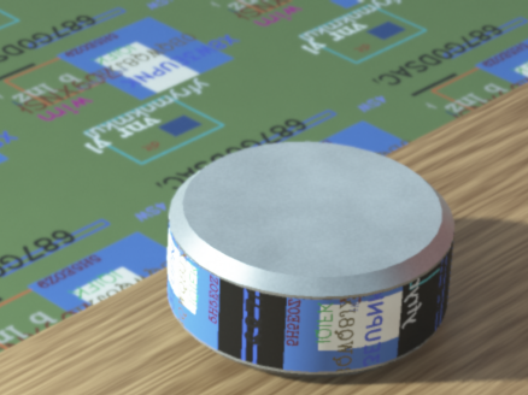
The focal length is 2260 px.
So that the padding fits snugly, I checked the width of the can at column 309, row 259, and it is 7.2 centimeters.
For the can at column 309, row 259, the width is 7.2 centimeters.
